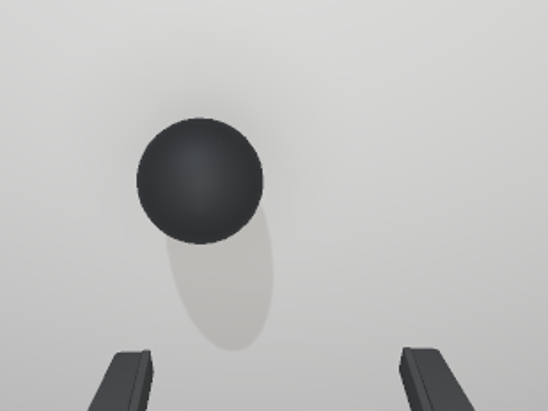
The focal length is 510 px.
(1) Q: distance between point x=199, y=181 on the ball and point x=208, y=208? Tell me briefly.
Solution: I get 9mm.
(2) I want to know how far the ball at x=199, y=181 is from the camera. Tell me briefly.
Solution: It's roughly 163mm from the lens.
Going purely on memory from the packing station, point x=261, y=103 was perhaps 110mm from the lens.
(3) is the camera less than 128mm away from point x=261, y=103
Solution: Nope.
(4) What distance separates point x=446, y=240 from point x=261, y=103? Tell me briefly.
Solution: About 107mm, straight-line.
